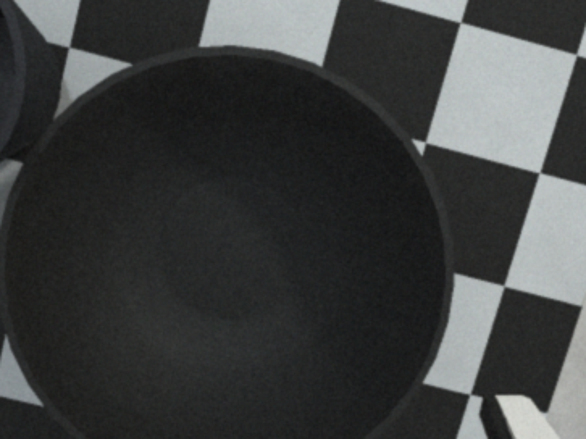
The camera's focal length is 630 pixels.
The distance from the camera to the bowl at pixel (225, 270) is 26.6 cm.
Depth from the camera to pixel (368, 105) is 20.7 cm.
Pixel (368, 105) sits 20.7 cm from the camera.
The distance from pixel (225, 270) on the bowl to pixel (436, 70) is 12.1 cm.
